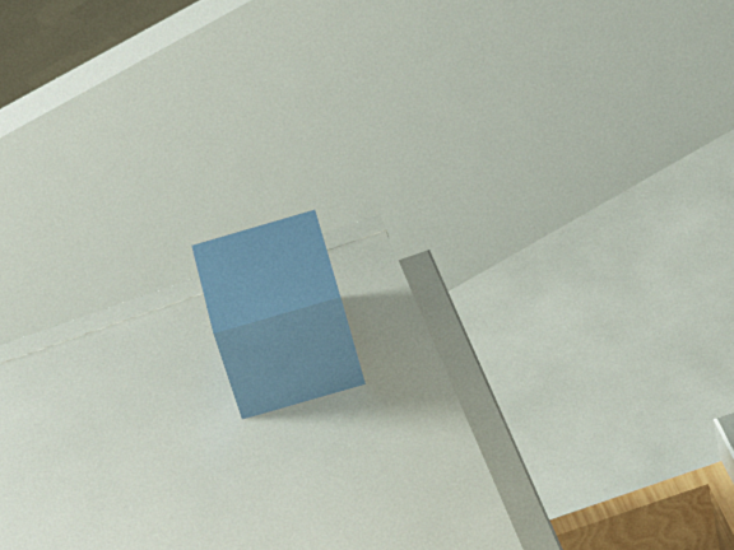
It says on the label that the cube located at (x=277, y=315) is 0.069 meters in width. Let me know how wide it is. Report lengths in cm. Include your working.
True size ≈ 6.9 cm (from the question)
There's nothing to calculate: the width is 6.9 cm.
